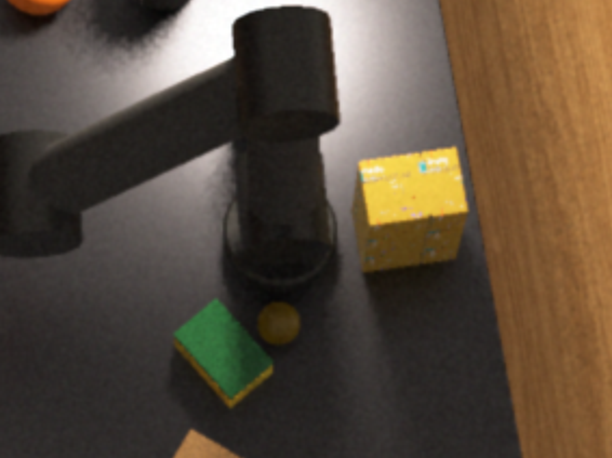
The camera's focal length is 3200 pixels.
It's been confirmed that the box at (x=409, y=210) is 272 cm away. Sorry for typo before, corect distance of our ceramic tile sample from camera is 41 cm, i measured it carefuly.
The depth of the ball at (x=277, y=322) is 280 cm.
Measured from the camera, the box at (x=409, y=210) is 272 cm away.
